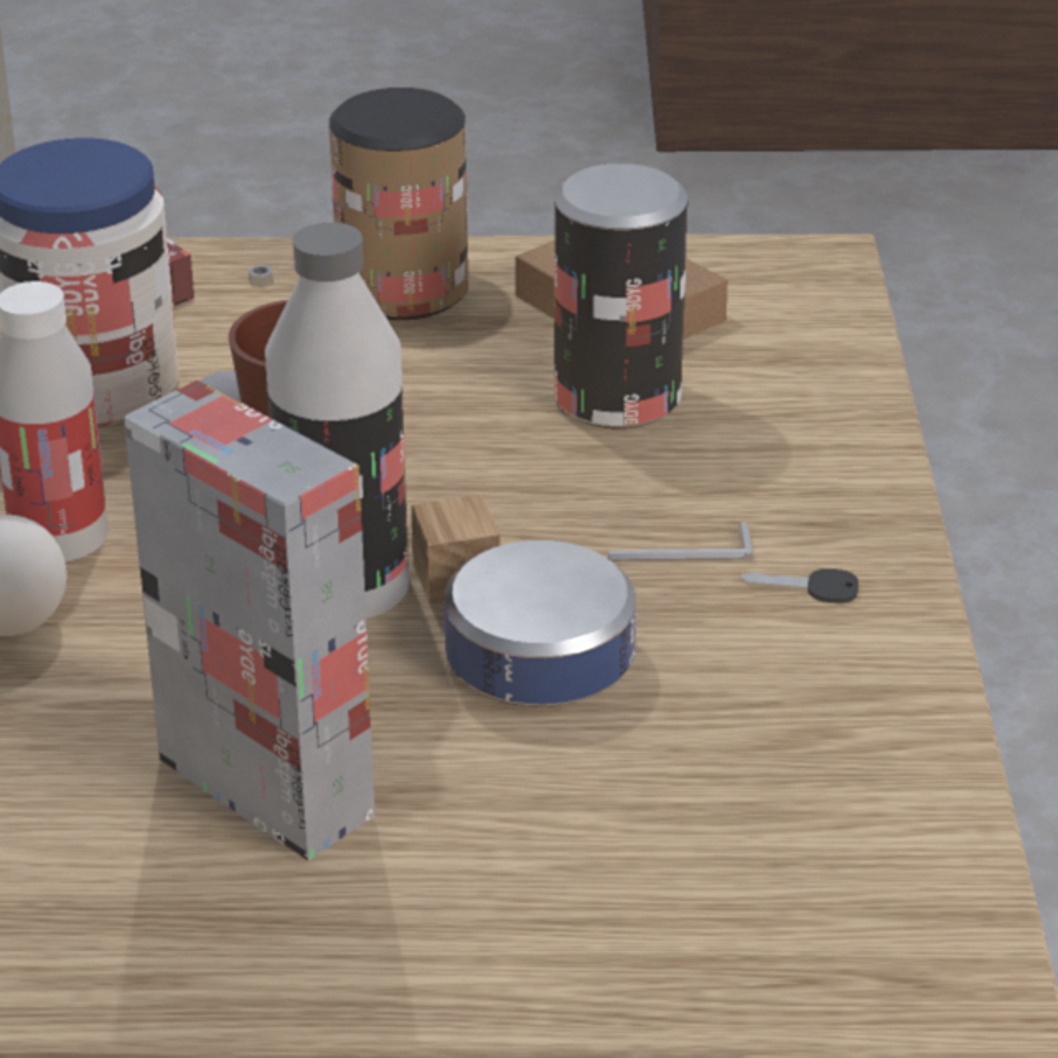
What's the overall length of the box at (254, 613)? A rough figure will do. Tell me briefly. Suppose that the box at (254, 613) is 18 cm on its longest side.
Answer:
Along its longest axis, the box at (254, 613) measures 18 cm.
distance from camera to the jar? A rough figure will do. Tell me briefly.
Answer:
The camera sees the jar at a depth of 122 cm.
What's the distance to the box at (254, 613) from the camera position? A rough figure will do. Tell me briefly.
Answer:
Seen from the camera, the box at (254, 613) lies at a depth of 95 cm.
